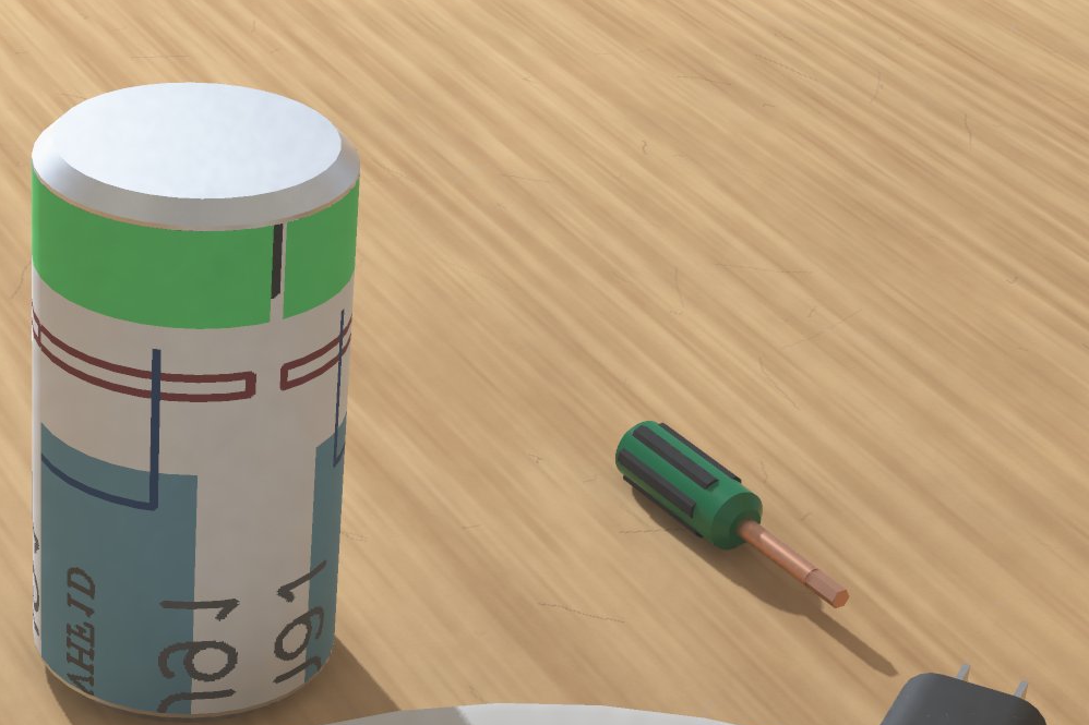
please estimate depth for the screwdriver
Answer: about 685 mm
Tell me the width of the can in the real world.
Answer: about 64 mm
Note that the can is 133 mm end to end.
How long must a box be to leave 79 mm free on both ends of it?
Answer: 291 mm
